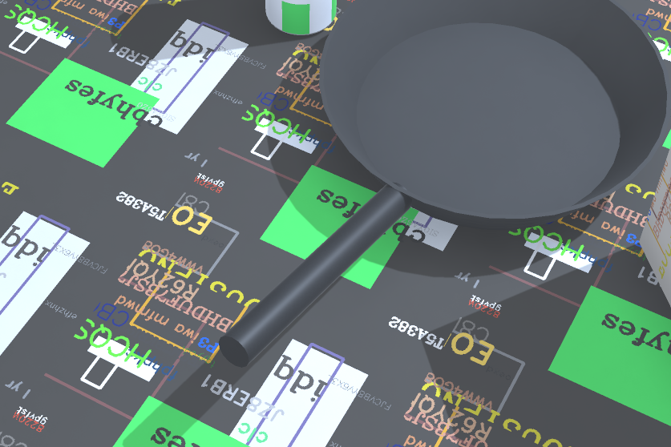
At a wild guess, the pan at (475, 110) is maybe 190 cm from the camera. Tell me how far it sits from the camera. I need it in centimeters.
98.4 cm.
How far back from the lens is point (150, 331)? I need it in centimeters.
87.5 cm.
